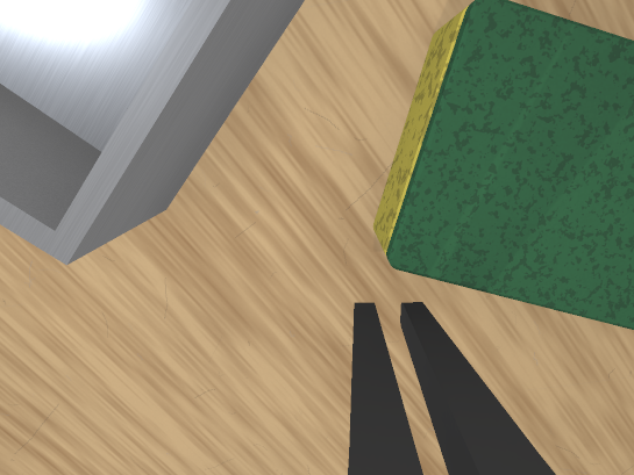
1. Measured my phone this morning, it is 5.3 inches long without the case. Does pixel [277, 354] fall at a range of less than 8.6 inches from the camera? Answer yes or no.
Yes
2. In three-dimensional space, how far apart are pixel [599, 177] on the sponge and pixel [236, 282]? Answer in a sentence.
A string stretched from pixel [599, 177] on the sponge to pixel [236, 282] would measure 4.7 inches.
